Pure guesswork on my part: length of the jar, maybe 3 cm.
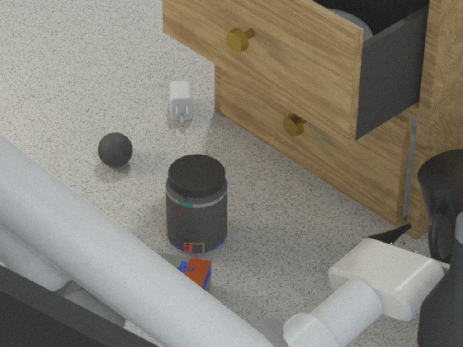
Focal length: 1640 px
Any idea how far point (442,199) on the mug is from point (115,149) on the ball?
46 cm
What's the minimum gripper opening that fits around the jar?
7 cm
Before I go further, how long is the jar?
11 cm
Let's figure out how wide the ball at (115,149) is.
4 cm
